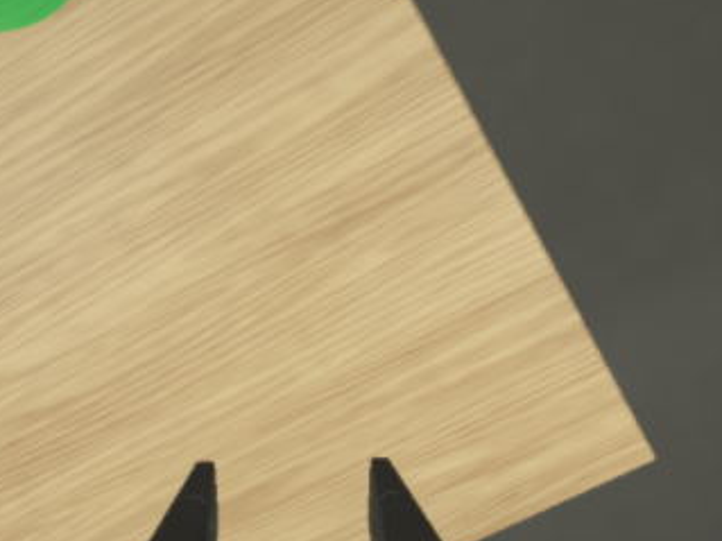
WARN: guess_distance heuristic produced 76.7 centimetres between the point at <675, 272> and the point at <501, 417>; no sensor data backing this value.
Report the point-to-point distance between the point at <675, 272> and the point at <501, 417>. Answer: It's about 117.1 centimetres.
